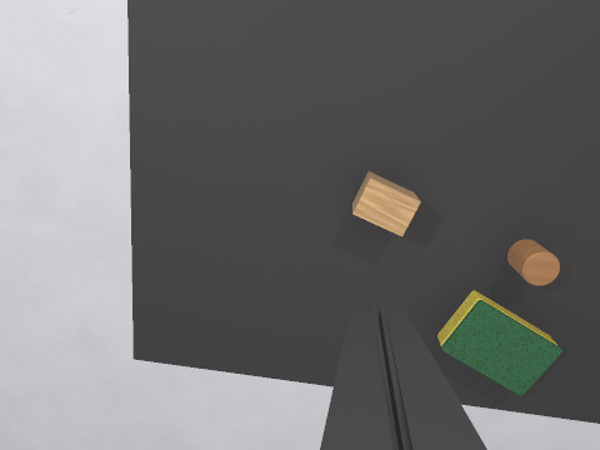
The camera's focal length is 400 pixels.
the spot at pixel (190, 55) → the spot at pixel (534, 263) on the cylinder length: 31.8 cm
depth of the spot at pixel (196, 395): 42.1 cm
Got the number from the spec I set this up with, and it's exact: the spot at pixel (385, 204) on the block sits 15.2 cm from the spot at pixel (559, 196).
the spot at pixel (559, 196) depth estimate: 32.2 cm
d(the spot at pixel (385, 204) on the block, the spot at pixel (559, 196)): 15.2 cm
